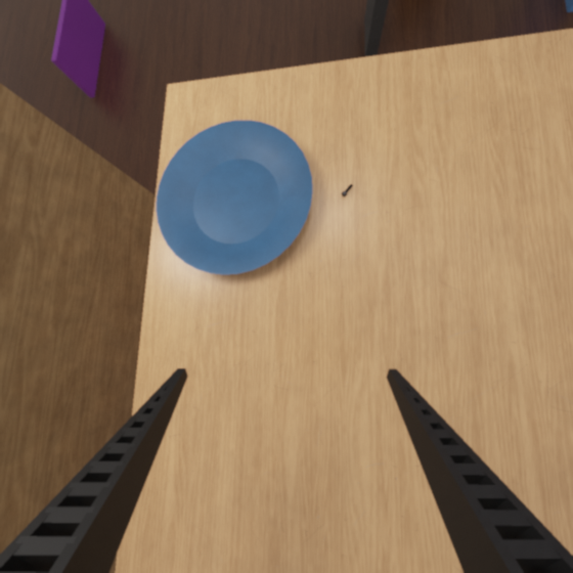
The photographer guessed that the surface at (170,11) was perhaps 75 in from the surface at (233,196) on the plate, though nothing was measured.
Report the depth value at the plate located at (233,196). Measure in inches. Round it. approx. 15 in
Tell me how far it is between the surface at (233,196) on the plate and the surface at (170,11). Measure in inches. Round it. approx. 97 in
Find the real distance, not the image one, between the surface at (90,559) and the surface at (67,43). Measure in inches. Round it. approx. 104 in
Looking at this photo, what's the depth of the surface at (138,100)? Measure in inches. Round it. approx. 64 in
